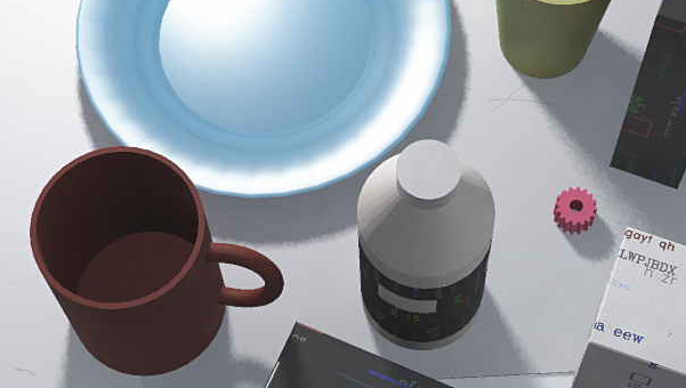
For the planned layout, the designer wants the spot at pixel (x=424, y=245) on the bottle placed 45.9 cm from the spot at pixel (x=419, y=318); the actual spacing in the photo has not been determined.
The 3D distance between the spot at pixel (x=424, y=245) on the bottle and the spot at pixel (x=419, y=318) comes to 8.1 cm.
